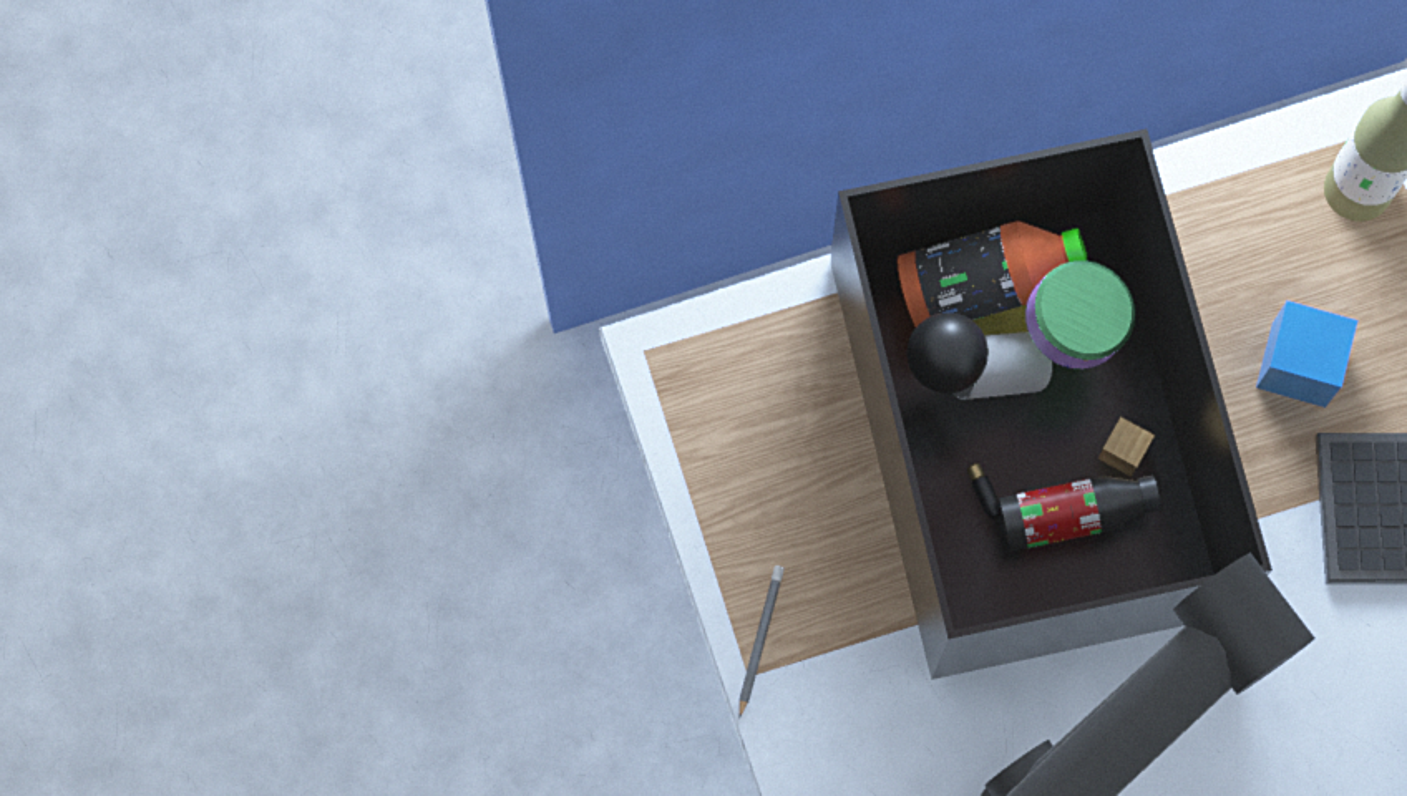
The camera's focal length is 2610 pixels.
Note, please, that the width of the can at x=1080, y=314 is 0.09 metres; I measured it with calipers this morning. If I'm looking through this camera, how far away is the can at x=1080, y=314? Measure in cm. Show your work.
Actual size ≈ 9.0 cm (as stated)
Edges: (1042, 352), (1117, 277)
Size in pixels = √((1117 − 1042)² + (352 − 277)²) = 106 px
Distance from the camera = focal length × actual size / size in pixels = 2610 × 9.0 / 106 = 221.6 cm
